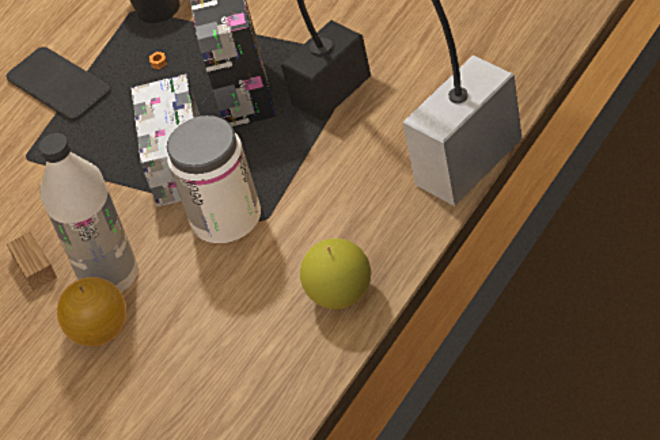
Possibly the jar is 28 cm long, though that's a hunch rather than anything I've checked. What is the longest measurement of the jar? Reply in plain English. The longest visible dimension of the jar is 14 cm.
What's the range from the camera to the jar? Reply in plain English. The depth of the jar is 177 cm.
